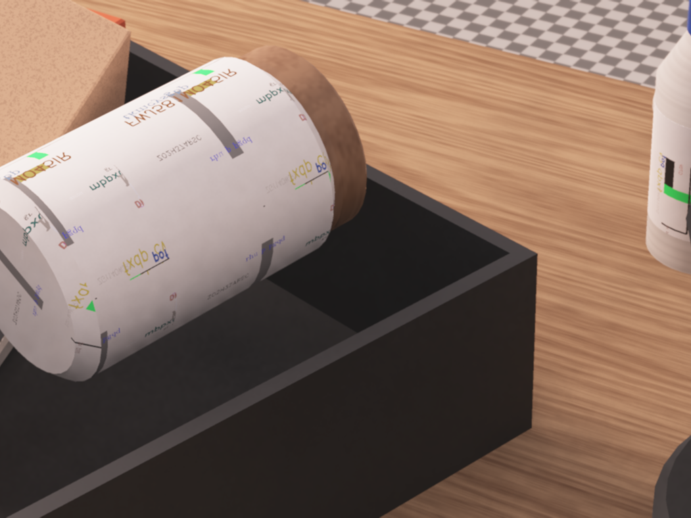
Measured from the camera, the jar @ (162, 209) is 76.3 centimeters away.
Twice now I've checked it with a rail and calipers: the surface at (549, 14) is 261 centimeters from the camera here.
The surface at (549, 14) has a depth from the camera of 261 centimeters.
